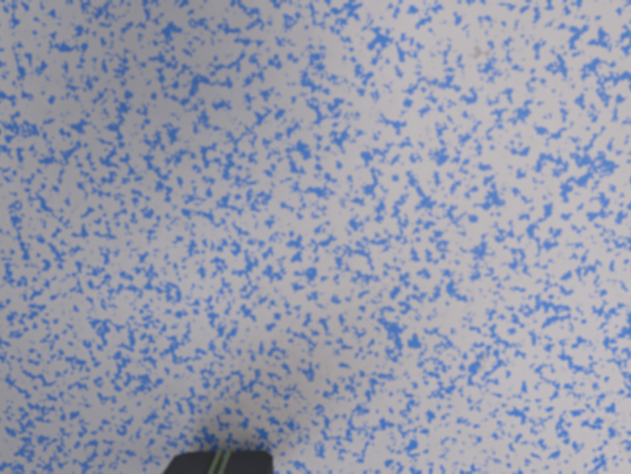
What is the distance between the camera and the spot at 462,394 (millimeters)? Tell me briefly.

Approximately 80 mm.

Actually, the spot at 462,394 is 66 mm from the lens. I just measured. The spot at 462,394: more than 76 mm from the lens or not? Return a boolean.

False

